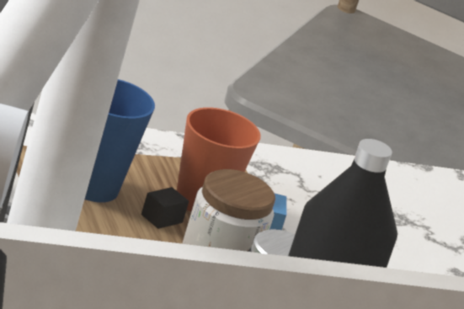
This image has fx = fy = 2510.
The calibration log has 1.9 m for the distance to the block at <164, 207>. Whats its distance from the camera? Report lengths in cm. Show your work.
Depth = 190.0 cm (from the question)
So the depth is 190.0 cm.
